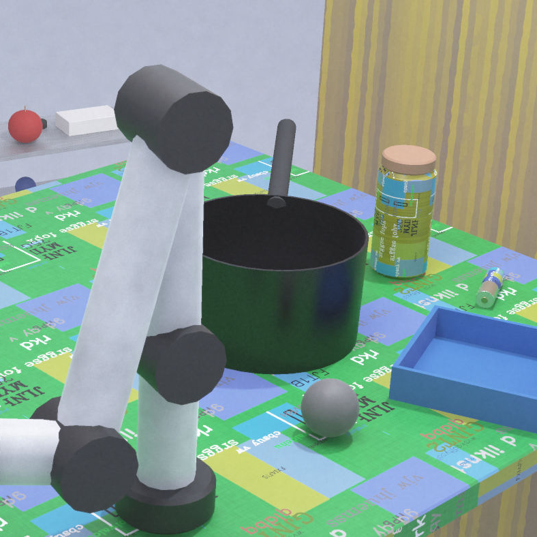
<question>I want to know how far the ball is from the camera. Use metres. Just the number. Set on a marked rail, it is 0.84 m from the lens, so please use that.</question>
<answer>0.84</answer>
